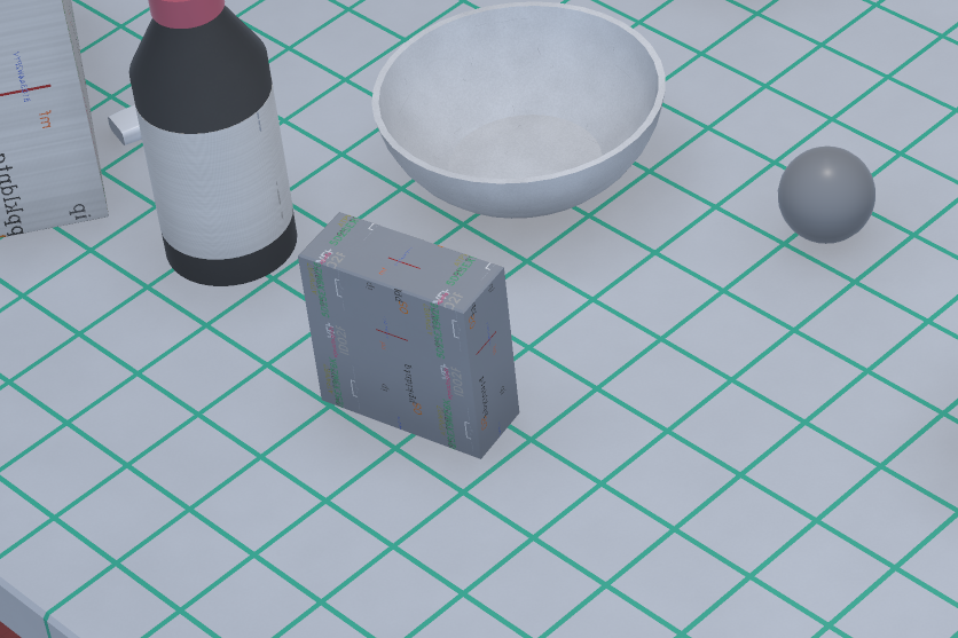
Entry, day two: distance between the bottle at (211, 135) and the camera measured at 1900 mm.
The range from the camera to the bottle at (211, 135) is 1900 mm.
